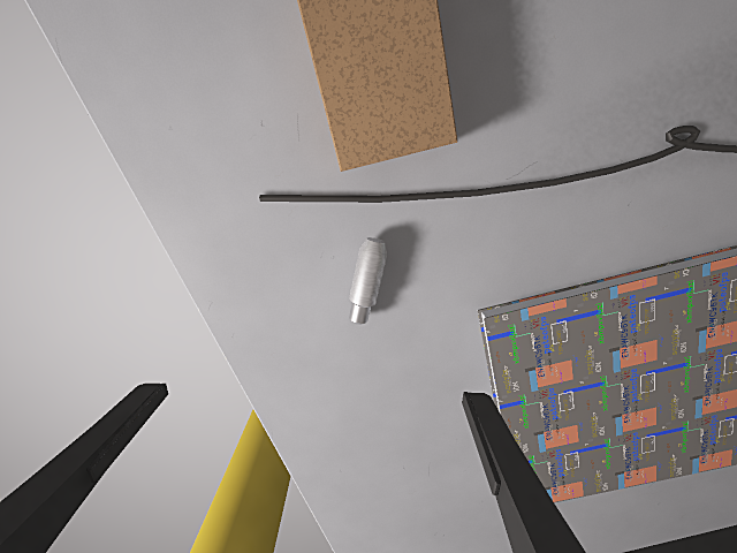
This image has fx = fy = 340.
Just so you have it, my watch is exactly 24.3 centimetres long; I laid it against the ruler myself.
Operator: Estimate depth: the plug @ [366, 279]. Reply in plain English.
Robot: The distance between the lens and the plug @ [366, 279] is 19 centimetres.
